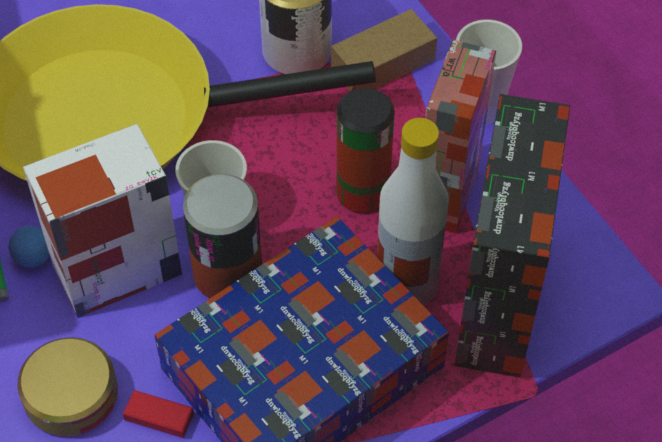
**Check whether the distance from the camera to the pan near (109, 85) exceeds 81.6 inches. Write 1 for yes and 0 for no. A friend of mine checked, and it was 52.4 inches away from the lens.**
0.

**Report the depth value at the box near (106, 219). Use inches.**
43.4 inches.

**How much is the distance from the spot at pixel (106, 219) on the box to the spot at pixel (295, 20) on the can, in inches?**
11.4 inches.

